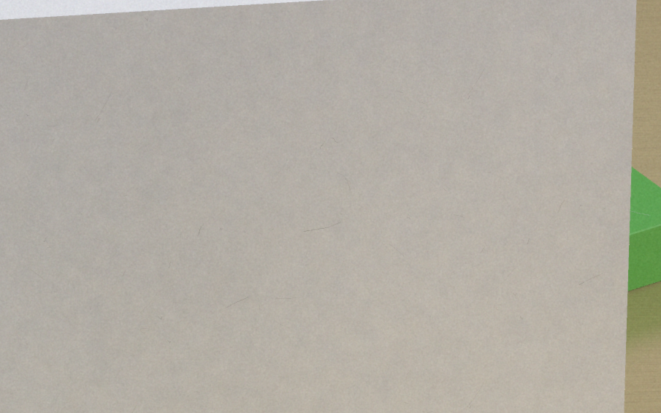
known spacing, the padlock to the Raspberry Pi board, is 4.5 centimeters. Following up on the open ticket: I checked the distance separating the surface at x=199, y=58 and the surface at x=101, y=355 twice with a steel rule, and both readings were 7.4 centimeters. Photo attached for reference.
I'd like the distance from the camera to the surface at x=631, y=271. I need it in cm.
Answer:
79.4
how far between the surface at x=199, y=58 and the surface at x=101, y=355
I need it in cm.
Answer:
7.4
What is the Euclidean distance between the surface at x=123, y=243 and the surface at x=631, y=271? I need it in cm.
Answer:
28.8
